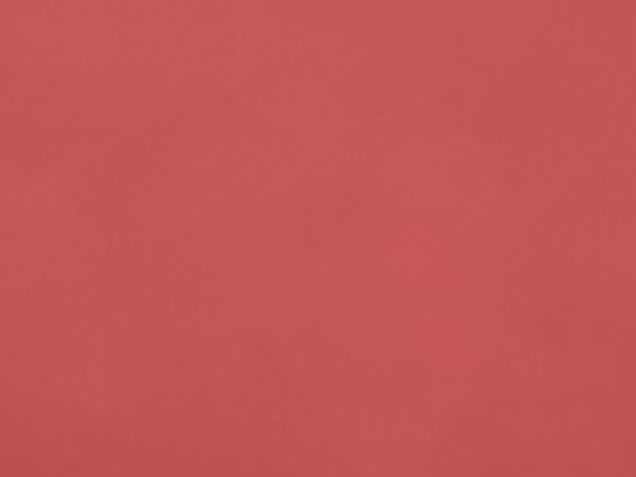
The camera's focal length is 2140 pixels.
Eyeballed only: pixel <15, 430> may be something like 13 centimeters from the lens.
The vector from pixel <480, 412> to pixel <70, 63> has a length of 8.1 centimeters.
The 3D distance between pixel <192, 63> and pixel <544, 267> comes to 5.8 centimeters.
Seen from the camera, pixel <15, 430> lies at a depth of 34.1 centimeters.
